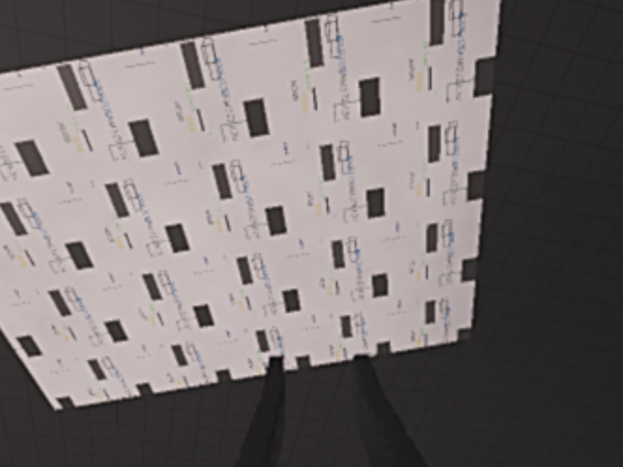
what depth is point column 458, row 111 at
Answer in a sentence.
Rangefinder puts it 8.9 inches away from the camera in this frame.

Point column 458, row 111 is at a depth of 8.9 inches.

